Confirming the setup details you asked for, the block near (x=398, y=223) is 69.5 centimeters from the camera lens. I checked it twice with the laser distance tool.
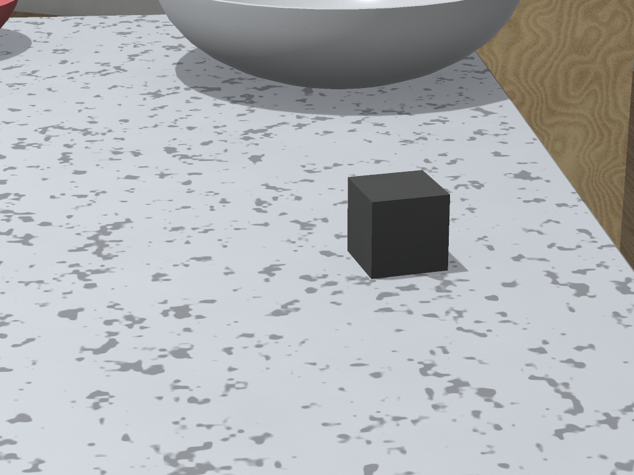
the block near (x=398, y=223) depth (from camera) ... 69.5 centimeters
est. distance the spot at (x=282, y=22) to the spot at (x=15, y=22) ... 36.2 centimeters
